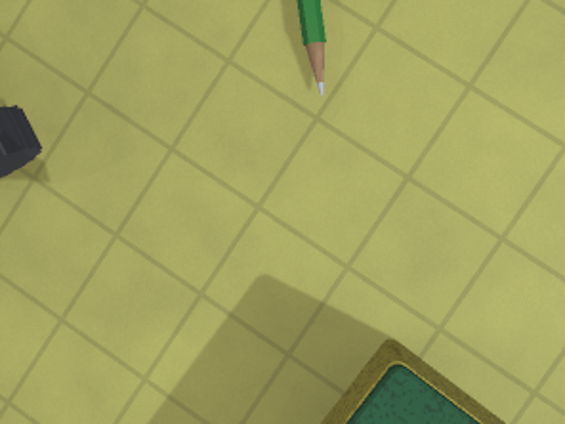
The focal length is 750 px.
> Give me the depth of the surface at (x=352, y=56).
26.1 cm.
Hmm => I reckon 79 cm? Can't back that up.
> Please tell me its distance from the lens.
26.1 cm.
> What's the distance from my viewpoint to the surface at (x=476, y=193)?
26.2 cm.
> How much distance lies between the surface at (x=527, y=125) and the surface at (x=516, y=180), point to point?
1.9 cm.
